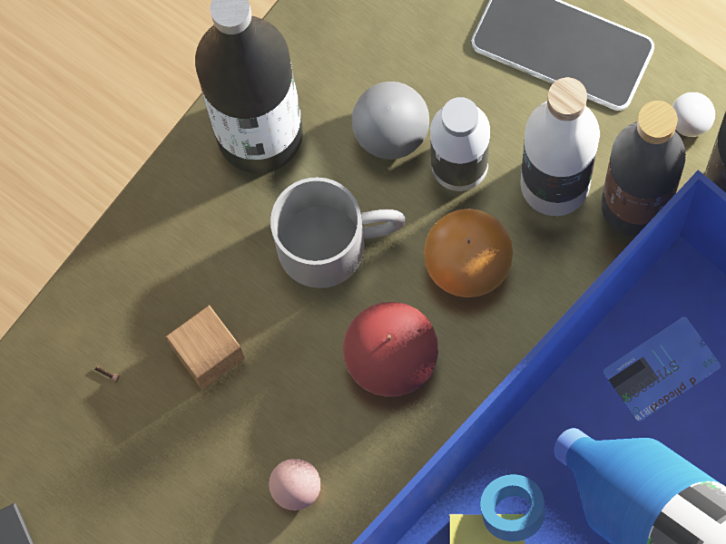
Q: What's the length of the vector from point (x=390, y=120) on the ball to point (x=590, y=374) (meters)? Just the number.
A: 0.27
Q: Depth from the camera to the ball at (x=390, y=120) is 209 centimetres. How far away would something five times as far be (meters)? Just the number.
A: 10.45
